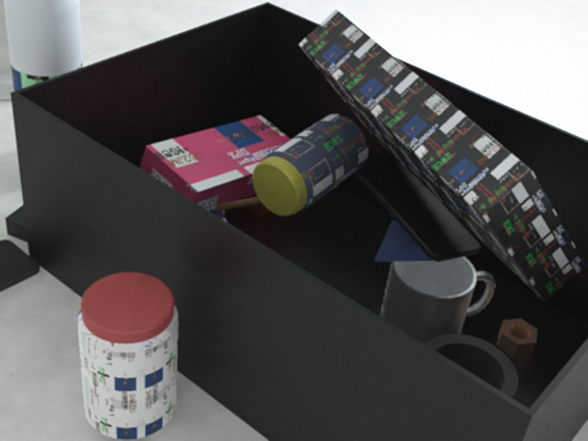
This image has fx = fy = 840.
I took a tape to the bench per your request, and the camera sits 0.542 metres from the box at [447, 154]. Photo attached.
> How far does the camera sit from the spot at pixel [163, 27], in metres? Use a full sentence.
The camera sees the spot at pixel [163, 27] at a depth of 1.209 metres.
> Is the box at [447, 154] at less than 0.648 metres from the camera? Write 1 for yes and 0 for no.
1
